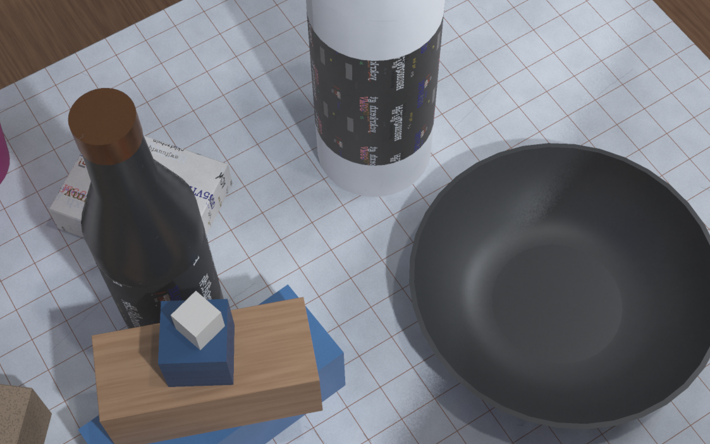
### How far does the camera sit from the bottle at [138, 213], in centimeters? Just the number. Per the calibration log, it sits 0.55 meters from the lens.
55

